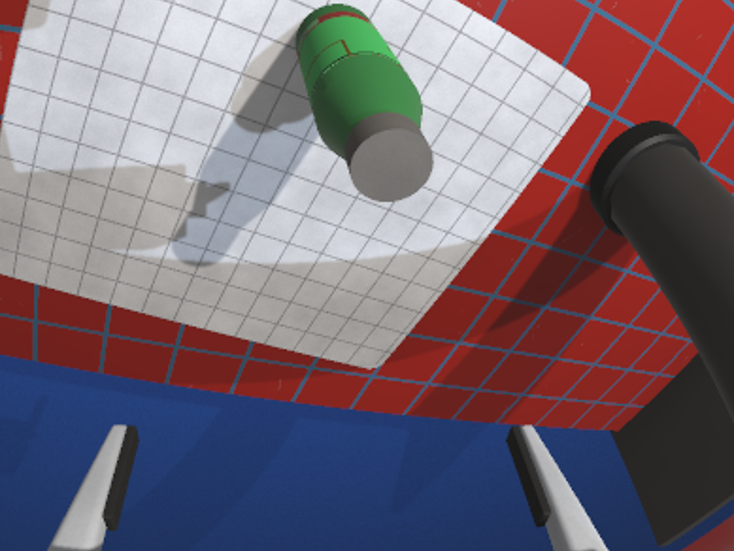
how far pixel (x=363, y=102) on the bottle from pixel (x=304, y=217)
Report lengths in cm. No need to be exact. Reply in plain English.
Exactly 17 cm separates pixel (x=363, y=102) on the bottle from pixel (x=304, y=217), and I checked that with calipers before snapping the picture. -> From pixel (x=363, y=102) on the bottle to pixel (x=304, y=217) it is 17 cm.
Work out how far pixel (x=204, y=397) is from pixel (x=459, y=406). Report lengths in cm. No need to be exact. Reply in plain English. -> In the real scene, pixel (x=204, y=397) and pixel (x=459, y=406) are separated by 112 cm, point to point.
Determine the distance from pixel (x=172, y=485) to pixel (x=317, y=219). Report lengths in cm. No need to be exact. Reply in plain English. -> Pixel (x=172, y=485) and pixel (x=317, y=219) are 176 cm apart.
